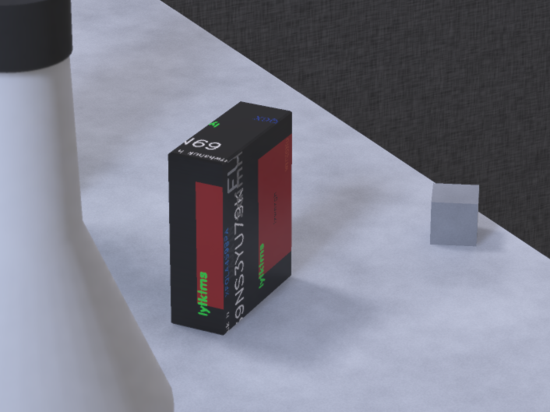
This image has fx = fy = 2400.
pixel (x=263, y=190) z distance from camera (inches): 42
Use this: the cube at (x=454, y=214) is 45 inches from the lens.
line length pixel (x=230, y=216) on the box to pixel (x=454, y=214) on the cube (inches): 6
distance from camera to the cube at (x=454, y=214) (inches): 45
